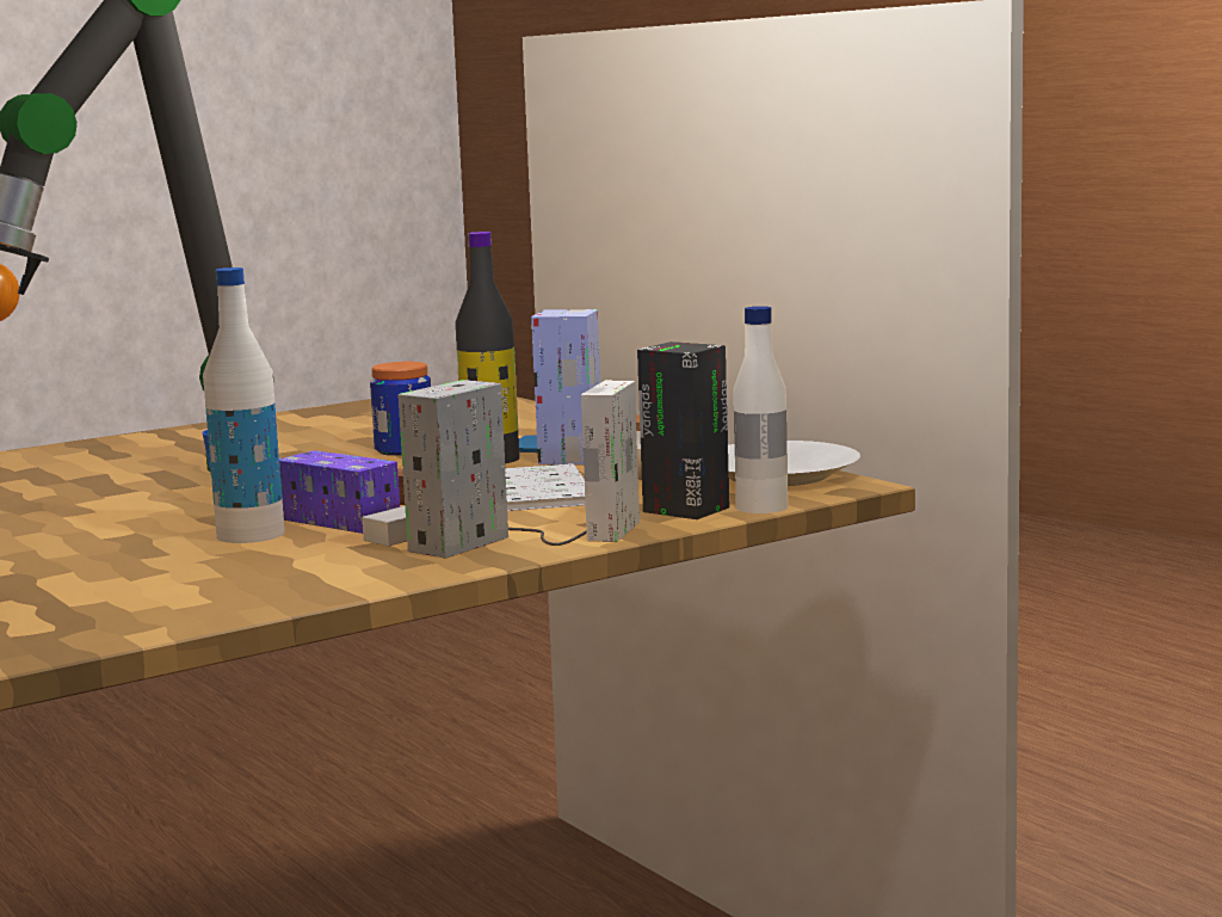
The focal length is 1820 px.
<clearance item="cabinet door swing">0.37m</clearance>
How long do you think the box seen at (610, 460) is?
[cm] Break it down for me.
Depth ≈ 196.6 cm
Edges: (607, 381), (613, 541)
Size in pixels = √((613 - 607)² + (541 - 381)²) = 160 px
Actual size = depth × size in pixels / focal length = 196.6 × 160 / 1820 = 17.3 cm
